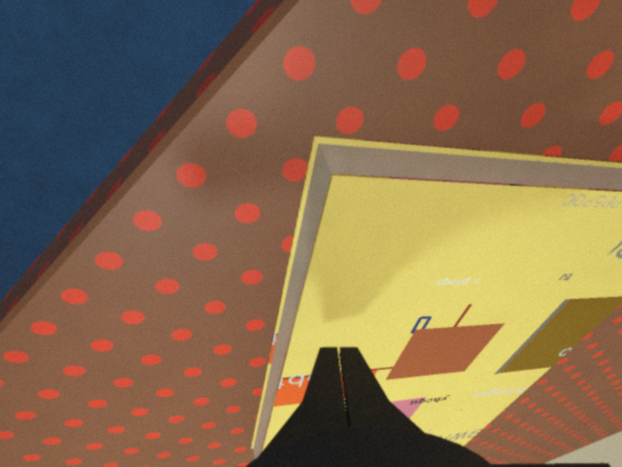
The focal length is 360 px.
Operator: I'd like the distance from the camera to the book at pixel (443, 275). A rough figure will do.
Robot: Maybe 0.12 metres.
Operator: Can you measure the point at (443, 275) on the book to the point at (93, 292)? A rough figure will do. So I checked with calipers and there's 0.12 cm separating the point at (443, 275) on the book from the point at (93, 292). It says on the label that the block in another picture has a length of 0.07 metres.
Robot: About 0.12 metres, going by the photo. Is 0.12 cm a typo?
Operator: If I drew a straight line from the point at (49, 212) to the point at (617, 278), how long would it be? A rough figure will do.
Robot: My estimate is 0.98 metres.
